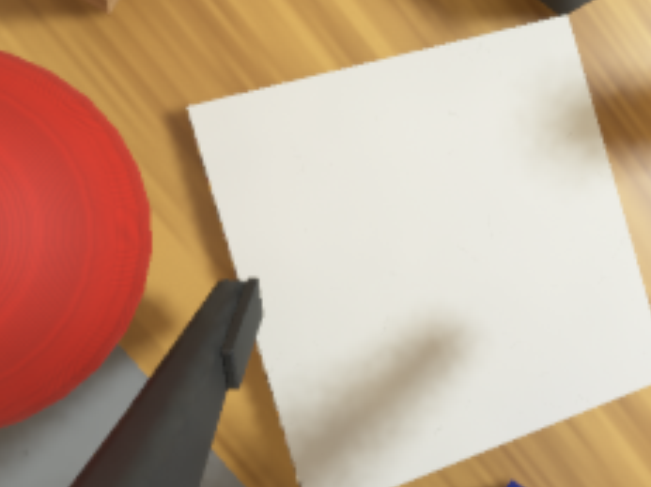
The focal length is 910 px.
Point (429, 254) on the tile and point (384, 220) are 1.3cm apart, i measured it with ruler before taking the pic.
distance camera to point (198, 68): 20.2cm
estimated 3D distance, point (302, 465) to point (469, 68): 9.7cm
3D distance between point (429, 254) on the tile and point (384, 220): 1.3cm
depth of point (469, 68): 20.7cm
